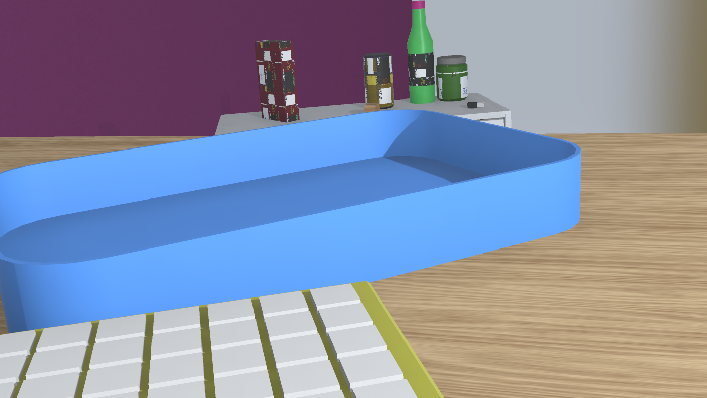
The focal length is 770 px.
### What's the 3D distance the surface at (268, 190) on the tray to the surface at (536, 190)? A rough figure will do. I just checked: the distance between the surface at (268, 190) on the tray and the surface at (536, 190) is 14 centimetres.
14 centimetres

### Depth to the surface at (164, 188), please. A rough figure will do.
37 centimetres

